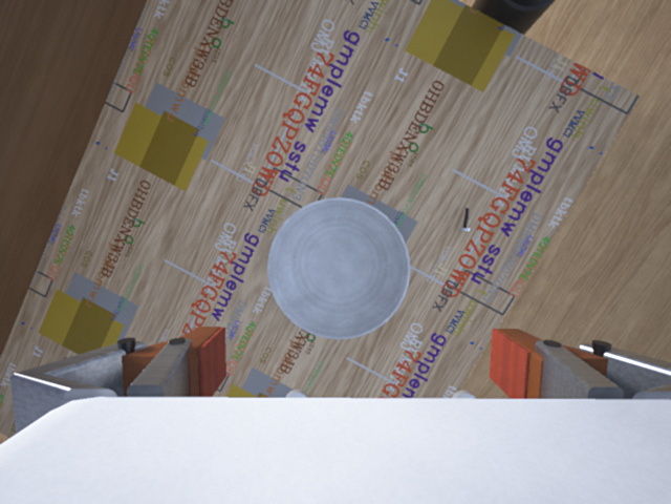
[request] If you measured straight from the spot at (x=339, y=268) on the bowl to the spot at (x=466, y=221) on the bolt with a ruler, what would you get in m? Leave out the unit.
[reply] 0.187
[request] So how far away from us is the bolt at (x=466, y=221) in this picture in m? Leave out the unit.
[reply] 0.411
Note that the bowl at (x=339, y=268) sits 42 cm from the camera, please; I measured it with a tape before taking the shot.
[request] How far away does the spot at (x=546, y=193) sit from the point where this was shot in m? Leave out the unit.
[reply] 0.399
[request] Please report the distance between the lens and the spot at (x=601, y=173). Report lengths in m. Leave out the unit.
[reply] 1.169
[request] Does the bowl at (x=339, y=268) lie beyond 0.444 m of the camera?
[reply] no
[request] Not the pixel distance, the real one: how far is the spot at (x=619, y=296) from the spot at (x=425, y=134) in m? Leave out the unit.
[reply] 1.346
